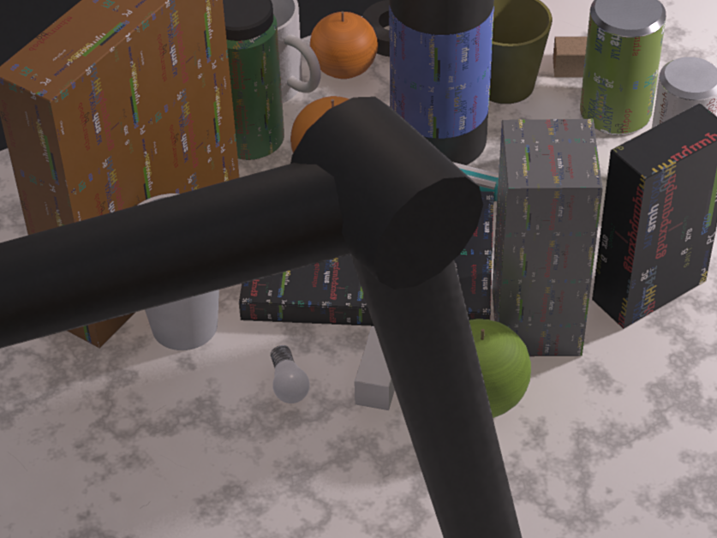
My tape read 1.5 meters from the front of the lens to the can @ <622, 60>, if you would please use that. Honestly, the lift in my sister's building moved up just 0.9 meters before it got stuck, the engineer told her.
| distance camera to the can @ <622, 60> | 1.5 meters. |
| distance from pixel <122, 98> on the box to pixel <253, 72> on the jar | 0.2 meters. |
